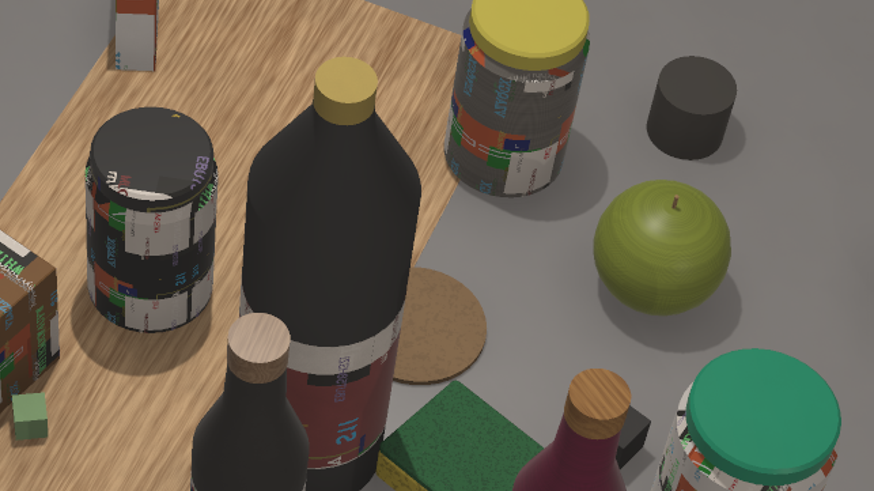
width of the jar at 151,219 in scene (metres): 0.074
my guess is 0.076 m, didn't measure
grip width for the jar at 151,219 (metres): 0.074
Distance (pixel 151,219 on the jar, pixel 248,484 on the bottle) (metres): 0.208
